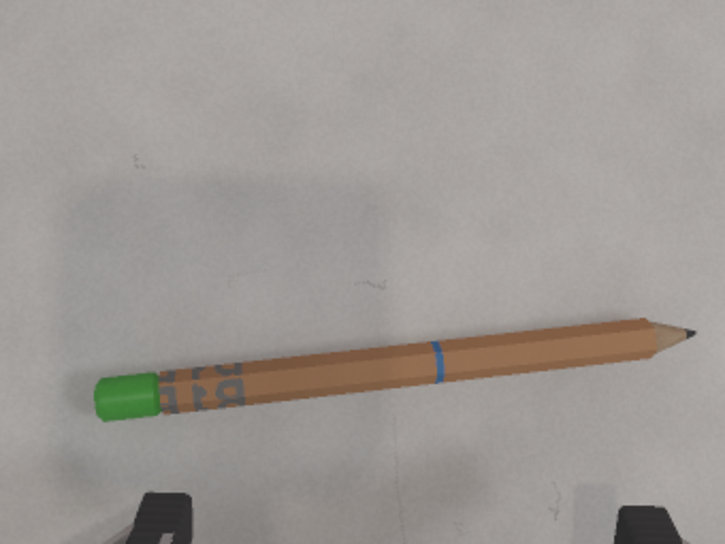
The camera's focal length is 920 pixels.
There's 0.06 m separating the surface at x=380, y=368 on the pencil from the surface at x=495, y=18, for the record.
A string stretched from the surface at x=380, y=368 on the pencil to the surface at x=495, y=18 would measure 0.06 m.
